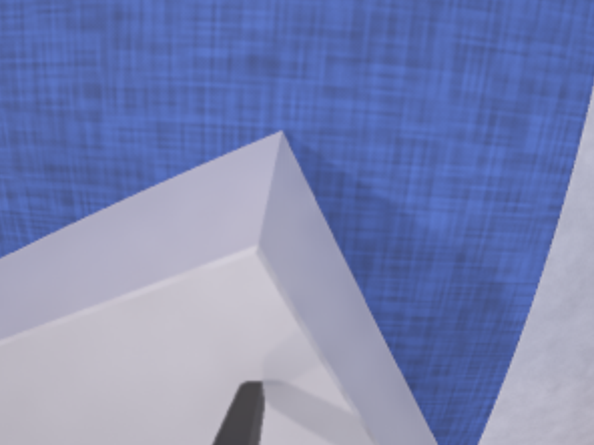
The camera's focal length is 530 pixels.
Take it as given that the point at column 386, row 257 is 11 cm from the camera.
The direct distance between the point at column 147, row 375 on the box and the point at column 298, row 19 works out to 6 cm.
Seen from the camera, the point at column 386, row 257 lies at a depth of 11 cm.
